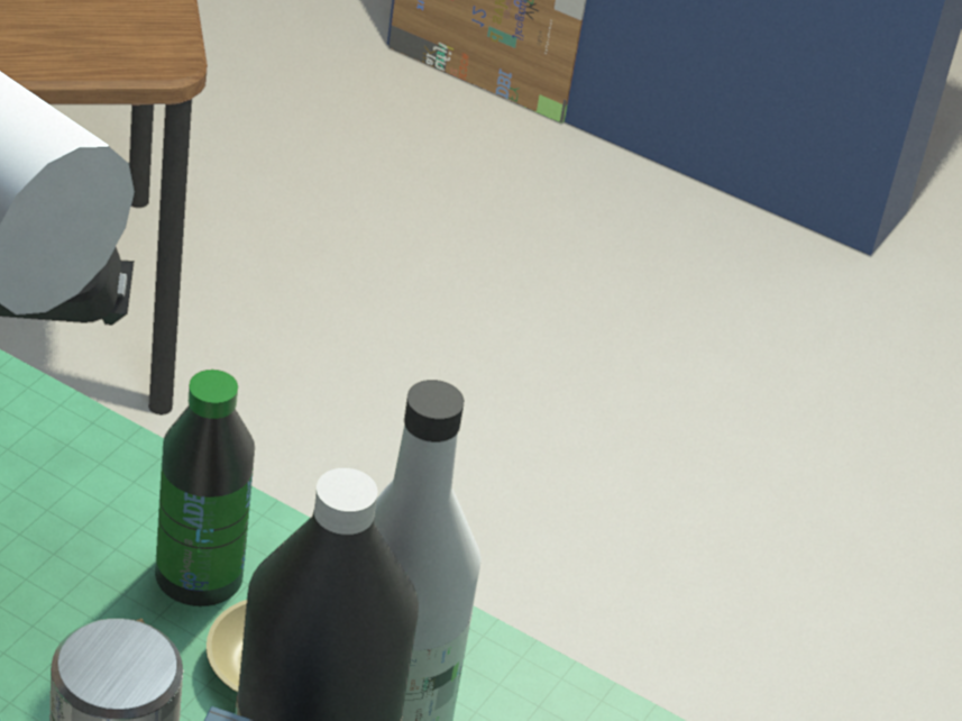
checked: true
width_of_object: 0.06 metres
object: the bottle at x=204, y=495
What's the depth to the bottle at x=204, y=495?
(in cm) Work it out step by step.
Physical size ≈ 6.0 cm (given)
Edges: (160, 484), (250, 491)
Size in pixels = √((250 - 160)² + (491 - 484)²) = 90 px
Focal length ≈ 2440 px
Depth = focal length · physical size / size in pixels = 2440 · 6.0 / 90 = 162.7 cm
